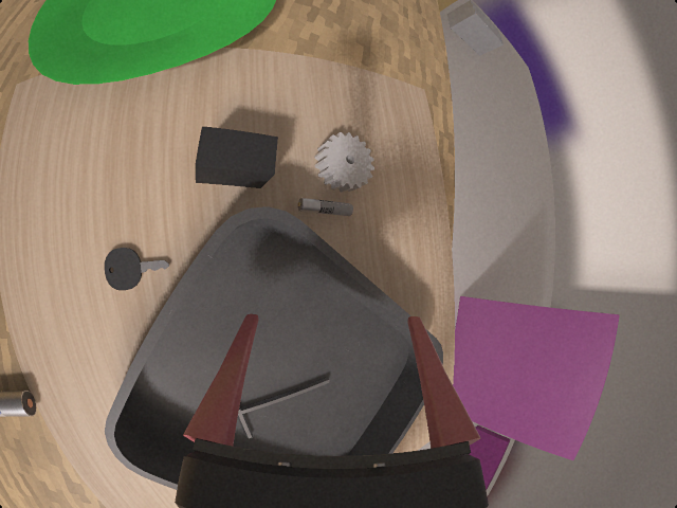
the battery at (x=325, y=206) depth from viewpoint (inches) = 8
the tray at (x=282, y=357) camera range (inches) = 7
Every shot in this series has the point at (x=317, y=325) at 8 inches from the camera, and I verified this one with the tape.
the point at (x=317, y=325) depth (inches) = 8
